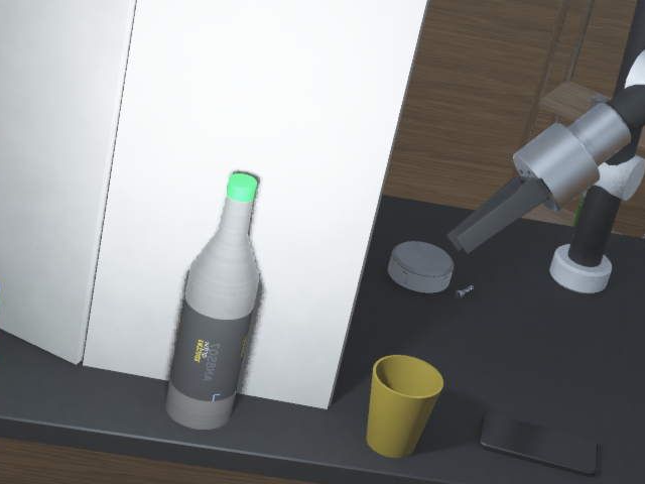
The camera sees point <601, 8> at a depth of 5.16 meters.
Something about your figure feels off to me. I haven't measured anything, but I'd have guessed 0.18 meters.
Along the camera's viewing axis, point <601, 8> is 5.16 meters out.
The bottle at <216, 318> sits 1.79 meters from the camera.
